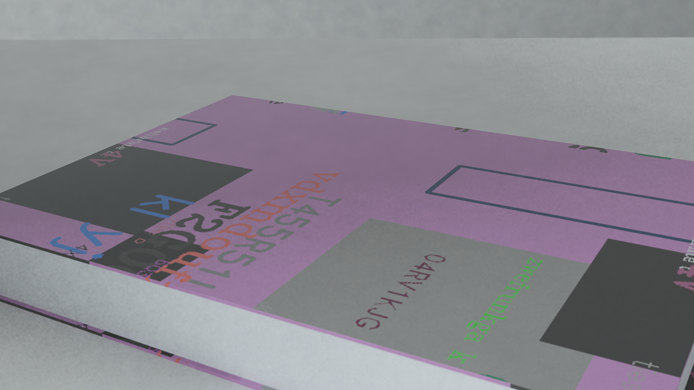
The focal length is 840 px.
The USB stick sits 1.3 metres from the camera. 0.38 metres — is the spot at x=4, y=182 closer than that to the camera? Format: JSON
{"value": true}

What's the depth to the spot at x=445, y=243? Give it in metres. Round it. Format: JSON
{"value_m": 0.22}

